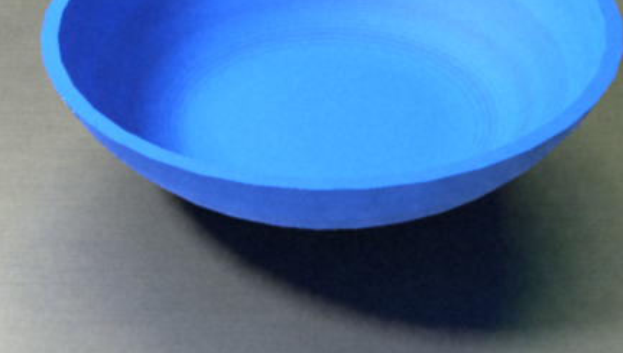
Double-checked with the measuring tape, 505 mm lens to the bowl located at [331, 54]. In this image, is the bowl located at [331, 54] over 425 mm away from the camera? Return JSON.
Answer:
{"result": true}
